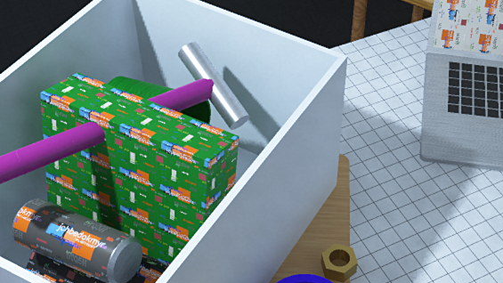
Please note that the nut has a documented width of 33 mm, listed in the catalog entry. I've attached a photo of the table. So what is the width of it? 33 mm
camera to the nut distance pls About 769 mm
